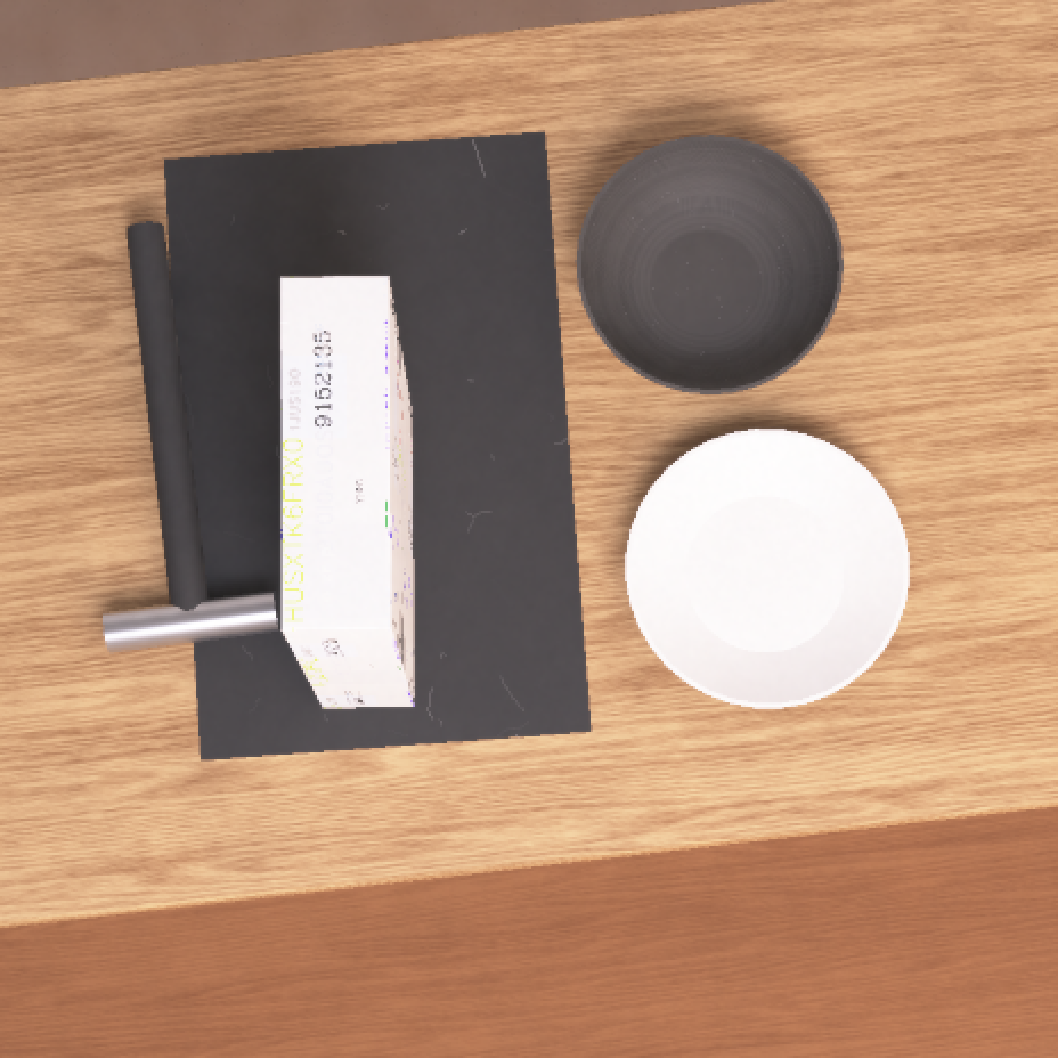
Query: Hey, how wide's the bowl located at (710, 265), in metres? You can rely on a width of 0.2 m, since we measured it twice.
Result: 0.2 m.
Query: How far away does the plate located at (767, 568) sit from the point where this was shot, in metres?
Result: About 2.08 m.
